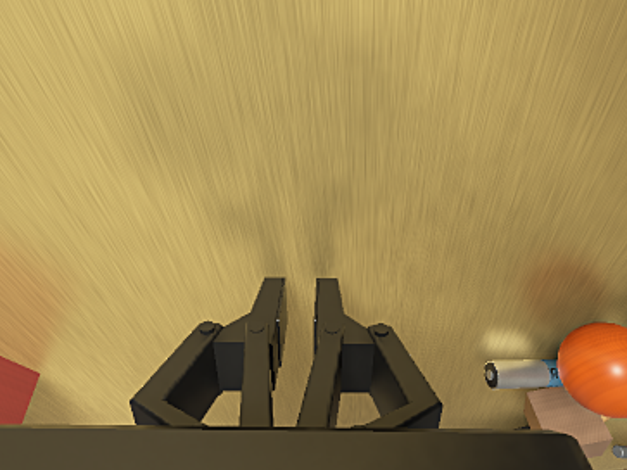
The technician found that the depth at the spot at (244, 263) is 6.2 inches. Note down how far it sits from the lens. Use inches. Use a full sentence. Along the camera's viewing axis, the spot at (244, 263) is 6.2 inches out.
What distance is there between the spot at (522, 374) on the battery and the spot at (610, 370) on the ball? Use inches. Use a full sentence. Measured point to point, the spot at (522, 374) on the battery and the spot at (610, 370) on the ball are 1.8 inches apart.
